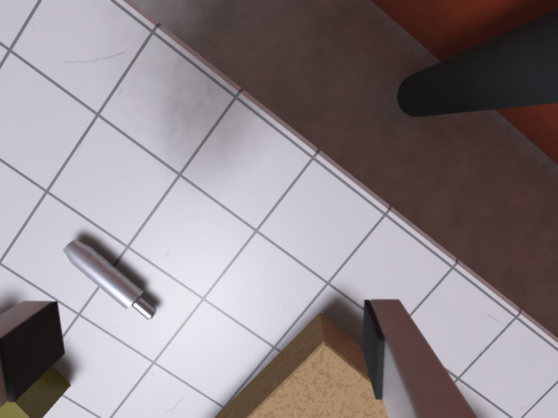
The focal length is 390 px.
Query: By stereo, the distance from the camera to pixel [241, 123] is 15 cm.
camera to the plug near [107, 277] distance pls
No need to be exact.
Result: It's 16 cm away.
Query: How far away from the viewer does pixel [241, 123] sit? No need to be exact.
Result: 15 cm.
